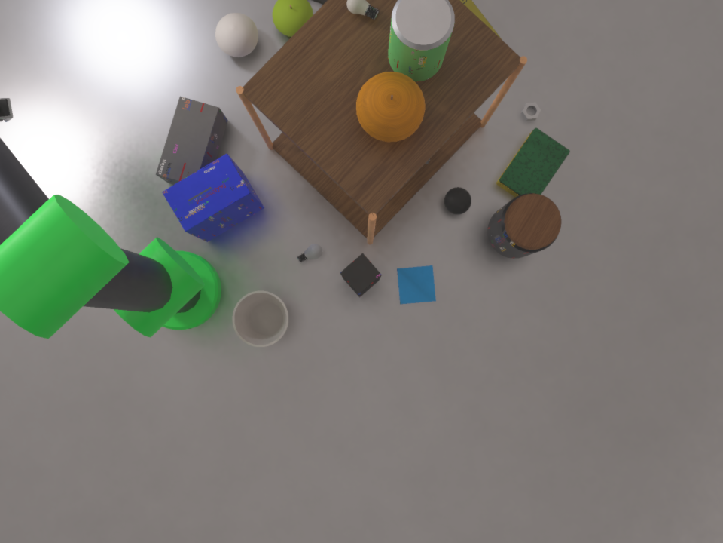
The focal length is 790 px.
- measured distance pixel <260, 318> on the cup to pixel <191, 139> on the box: 29.4 centimetres
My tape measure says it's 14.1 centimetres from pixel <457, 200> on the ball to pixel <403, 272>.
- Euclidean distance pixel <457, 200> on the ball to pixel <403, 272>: 14.1 centimetres
